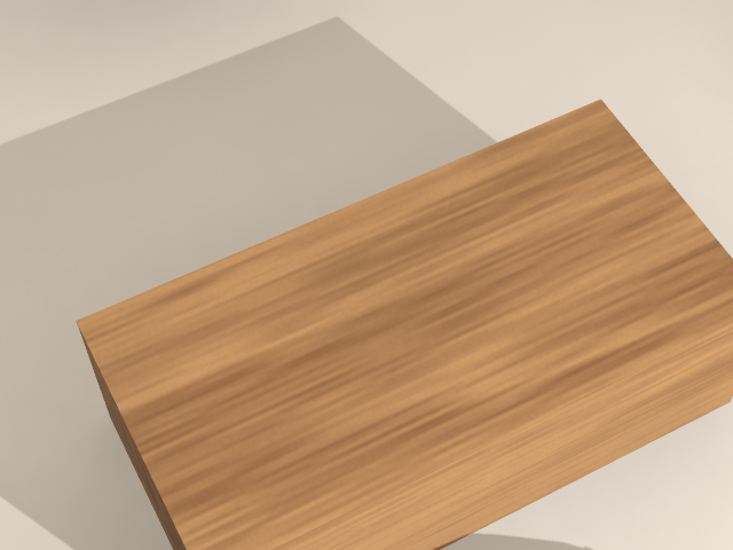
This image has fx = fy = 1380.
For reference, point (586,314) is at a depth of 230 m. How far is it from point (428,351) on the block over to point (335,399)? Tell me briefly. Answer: Close to 18 millimetres.
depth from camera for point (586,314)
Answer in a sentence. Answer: I think there's been a mix-up: it looks like 229 millimetres, not 230 m.
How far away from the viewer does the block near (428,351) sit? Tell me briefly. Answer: Estimated at 226 millimetres.
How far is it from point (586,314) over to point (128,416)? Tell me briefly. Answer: Just about 76 millimetres.
